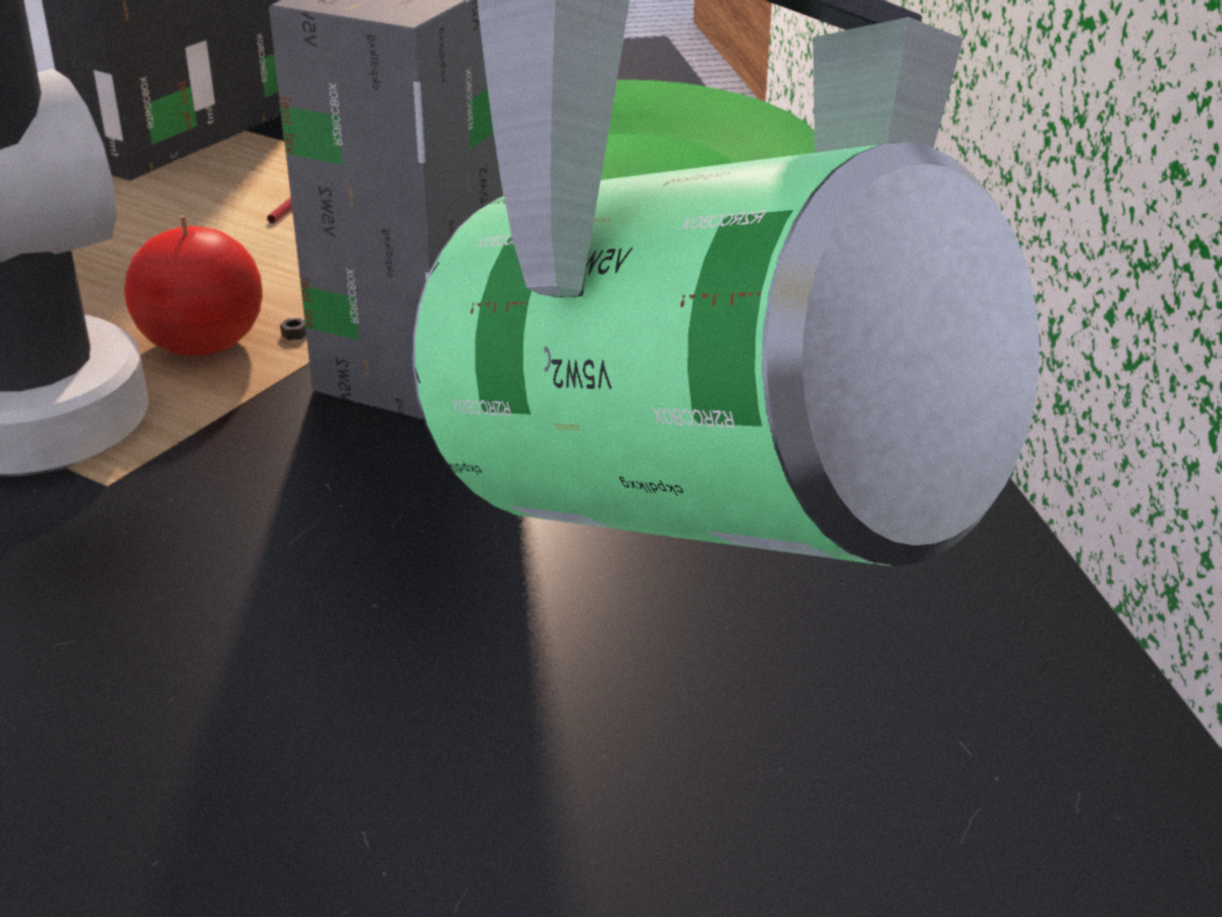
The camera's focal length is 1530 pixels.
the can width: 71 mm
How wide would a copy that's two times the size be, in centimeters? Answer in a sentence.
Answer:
Going by the figure you gave, it's 14.2 cm.
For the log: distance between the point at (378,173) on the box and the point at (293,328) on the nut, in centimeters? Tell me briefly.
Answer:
15.8 cm
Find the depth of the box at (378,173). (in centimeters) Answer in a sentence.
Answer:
The depth is 70.5 cm.
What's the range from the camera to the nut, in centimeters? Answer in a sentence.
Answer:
It's 83.5 cm away.
